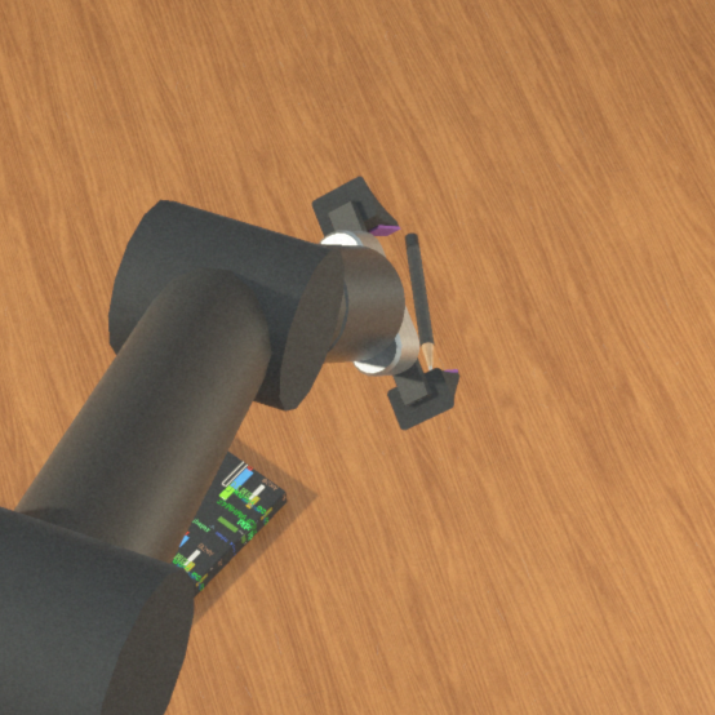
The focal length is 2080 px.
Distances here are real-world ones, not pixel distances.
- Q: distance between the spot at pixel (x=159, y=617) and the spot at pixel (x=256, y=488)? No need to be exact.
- 80 centimeters
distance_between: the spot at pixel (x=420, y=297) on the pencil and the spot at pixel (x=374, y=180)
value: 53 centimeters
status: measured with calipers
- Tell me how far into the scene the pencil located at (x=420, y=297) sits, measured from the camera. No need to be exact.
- 149 centimeters
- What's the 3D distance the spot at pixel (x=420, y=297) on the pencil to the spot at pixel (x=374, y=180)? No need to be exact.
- 53 centimeters
